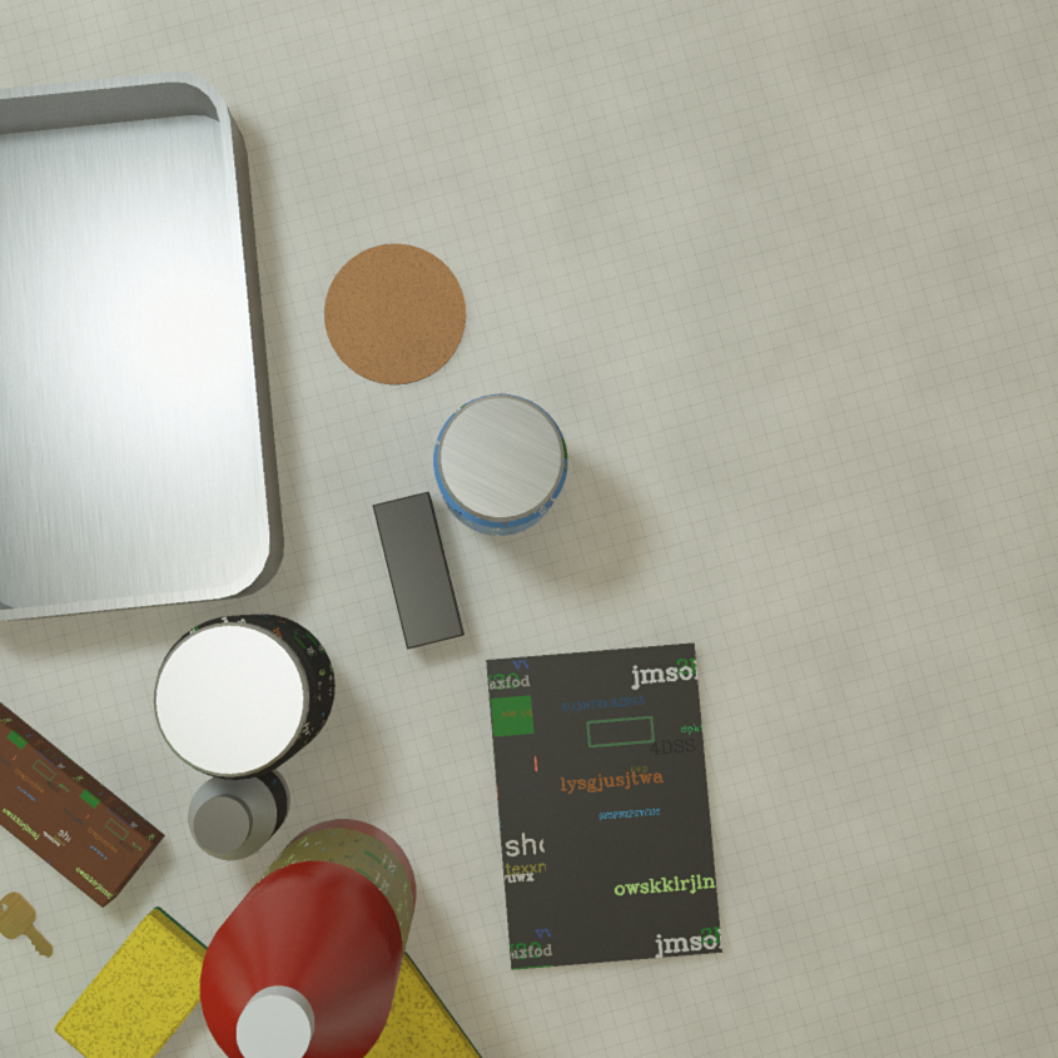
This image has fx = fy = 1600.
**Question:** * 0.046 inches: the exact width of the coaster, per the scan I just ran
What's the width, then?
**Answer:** It looks closer to 3.4 inches, so I'd double-check that 0.046 inches.

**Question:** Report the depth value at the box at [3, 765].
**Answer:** approx. 36.6 inches

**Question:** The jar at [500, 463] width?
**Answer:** approx. 2.8 inches

